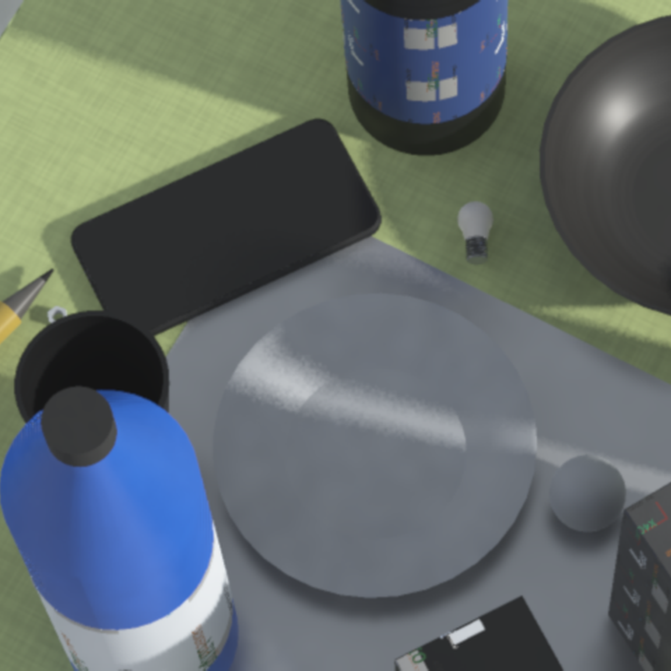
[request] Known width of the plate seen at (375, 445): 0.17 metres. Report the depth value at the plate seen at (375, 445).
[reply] About 1.54 metres.
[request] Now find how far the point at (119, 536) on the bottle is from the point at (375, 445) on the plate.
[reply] About 0.3 metres.
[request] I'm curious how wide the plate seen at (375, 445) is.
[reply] 0.17 metres.
